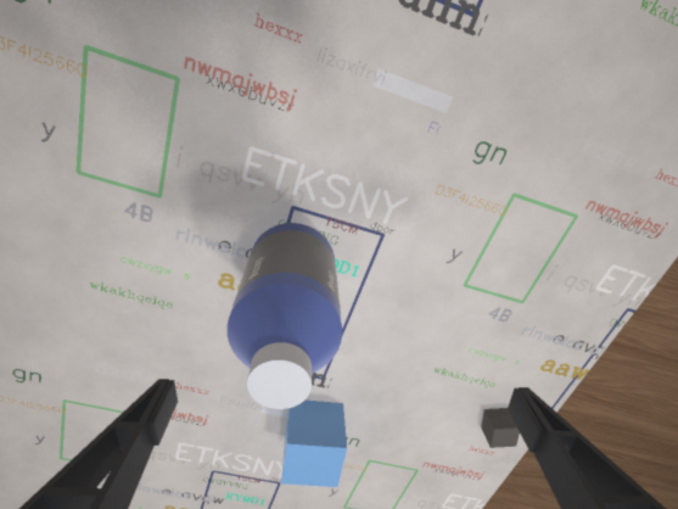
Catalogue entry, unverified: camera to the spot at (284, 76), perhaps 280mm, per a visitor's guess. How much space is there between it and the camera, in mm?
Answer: about 253mm
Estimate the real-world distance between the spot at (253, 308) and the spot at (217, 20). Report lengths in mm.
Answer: about 170mm
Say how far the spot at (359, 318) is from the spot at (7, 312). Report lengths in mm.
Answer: about 278mm
